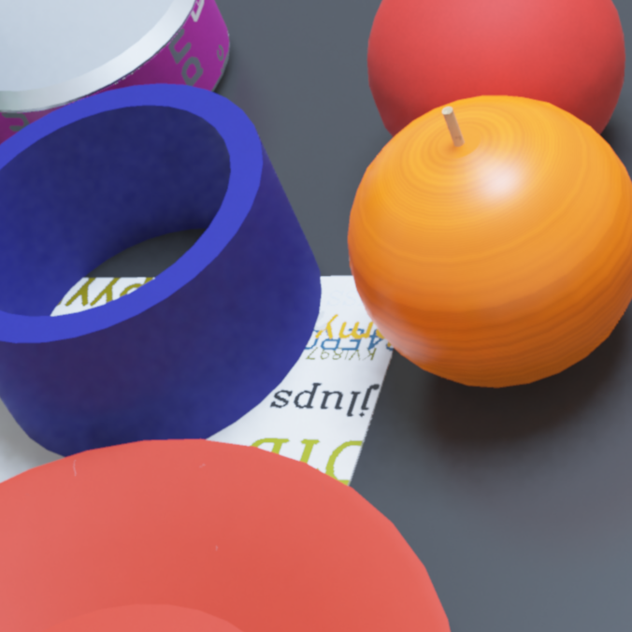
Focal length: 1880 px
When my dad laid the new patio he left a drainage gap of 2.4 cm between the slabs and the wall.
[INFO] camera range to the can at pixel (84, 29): 56.7 cm.
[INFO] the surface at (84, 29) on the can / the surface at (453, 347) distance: 19.4 cm.
